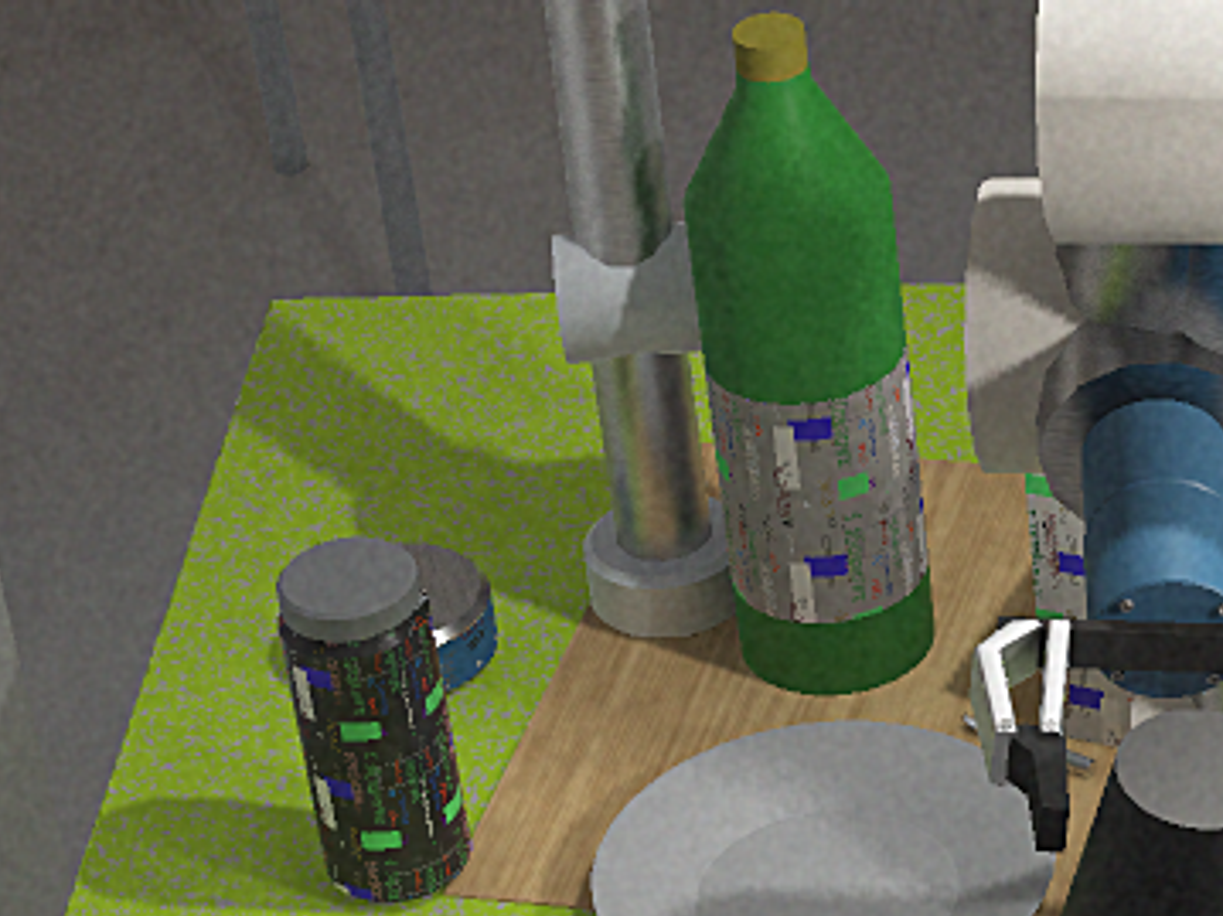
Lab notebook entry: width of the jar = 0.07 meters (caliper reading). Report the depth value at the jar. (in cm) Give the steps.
Physical span = 7.0 cm (your figure)
Endpoints: (301, 733), (445, 706)
Span in pixels = √((445 − 301)² + (733 − 706)²) = 147 px
Focal length ≈ 5130 px
Depth = focal length × physical span ÷ span in pixels = 5130 × 7.0 ÷ 147 = 244.3 cm
